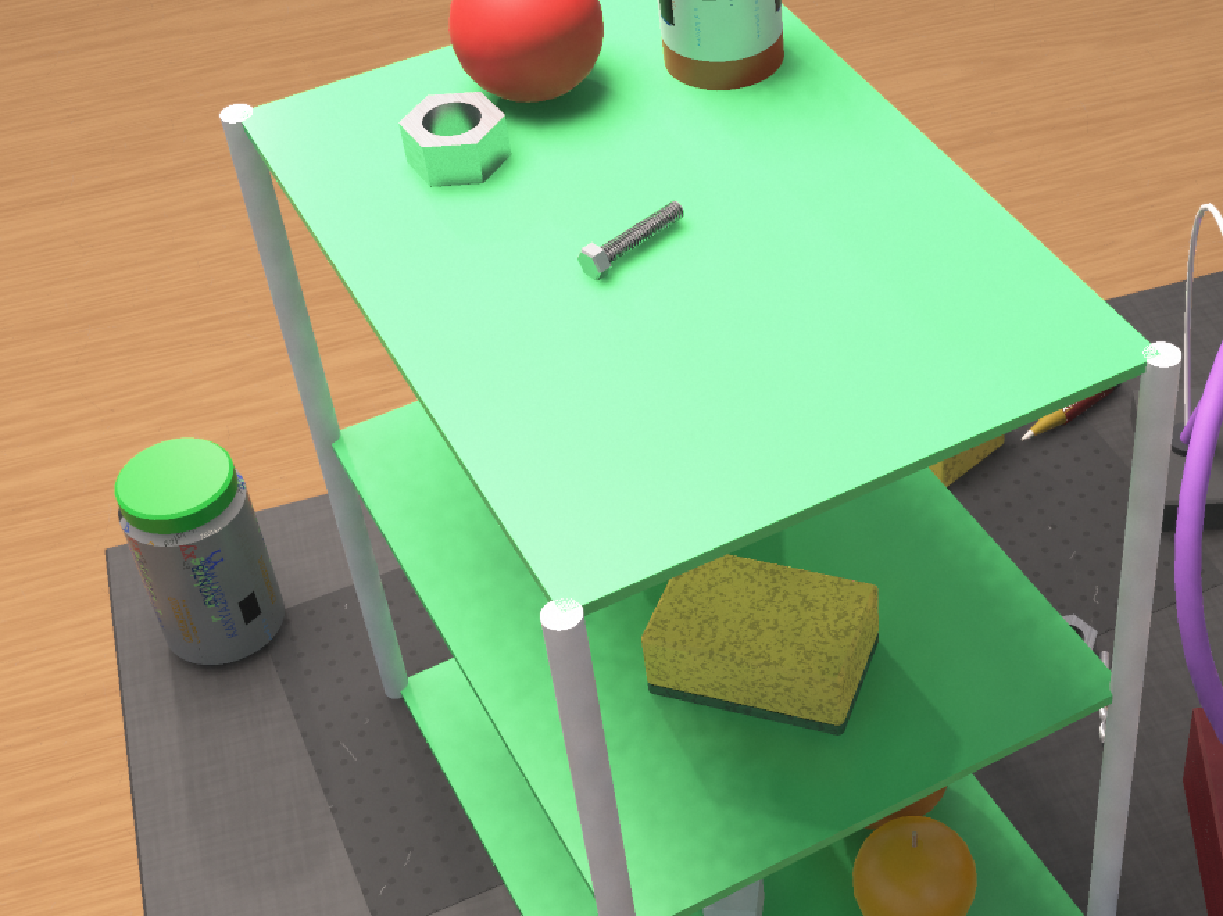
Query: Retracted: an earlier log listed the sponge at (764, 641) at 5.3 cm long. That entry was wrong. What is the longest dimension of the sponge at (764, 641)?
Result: 9.7 cm
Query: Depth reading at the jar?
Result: 111.1 cm
